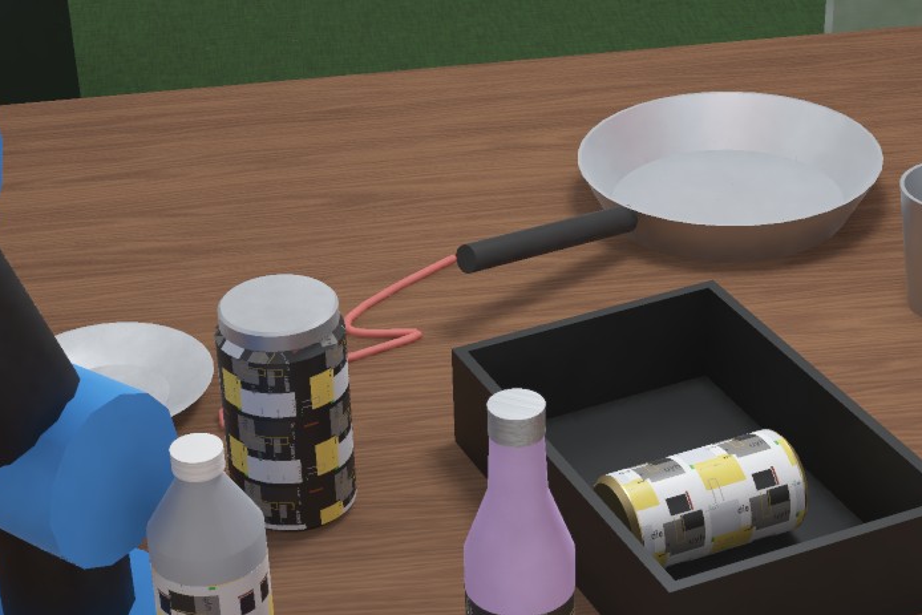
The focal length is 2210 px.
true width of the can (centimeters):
6.4
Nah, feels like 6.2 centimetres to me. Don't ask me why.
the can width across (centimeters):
6.4
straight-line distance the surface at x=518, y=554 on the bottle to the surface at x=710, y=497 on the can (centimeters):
23.8
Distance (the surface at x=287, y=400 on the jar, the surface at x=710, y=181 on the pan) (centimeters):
58.1
